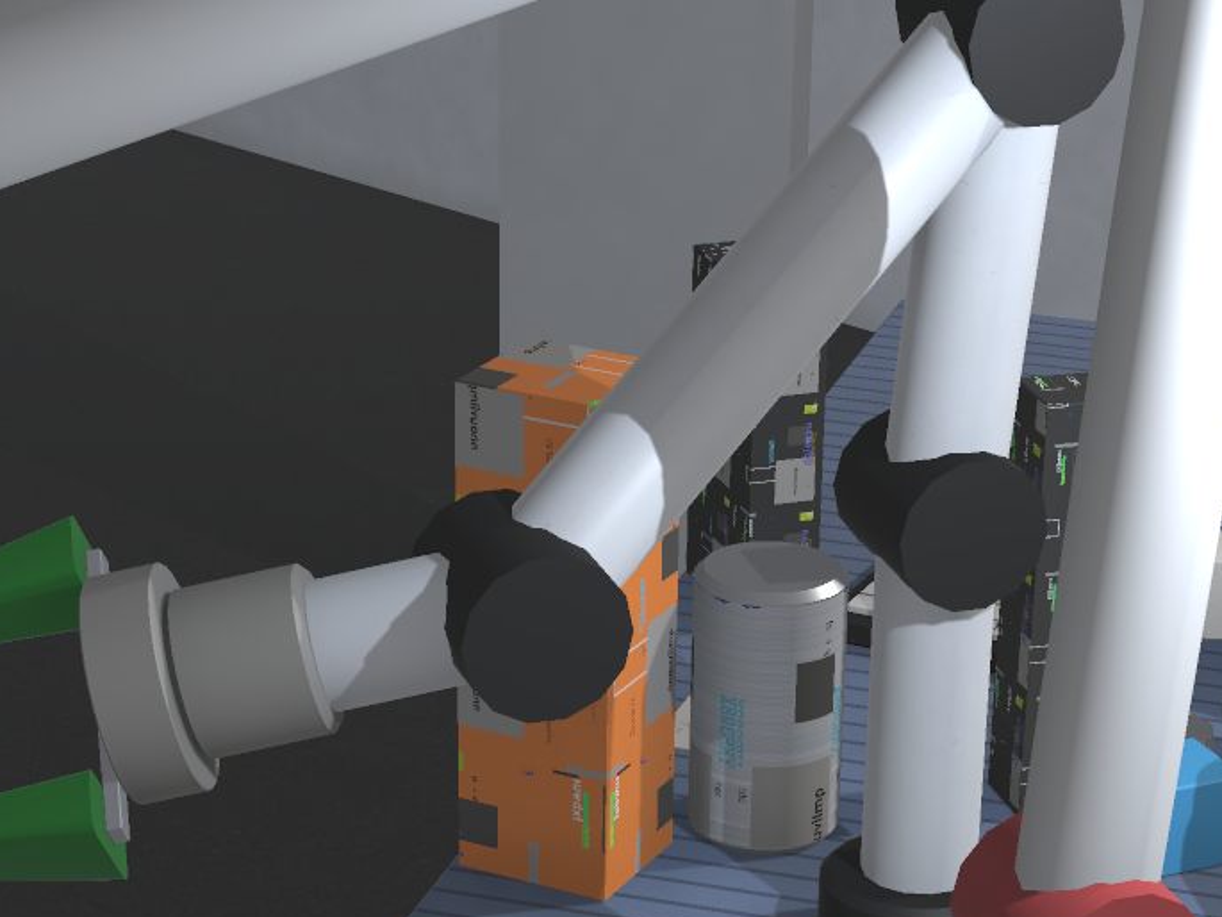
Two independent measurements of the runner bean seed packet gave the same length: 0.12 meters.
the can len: 0.13 meters
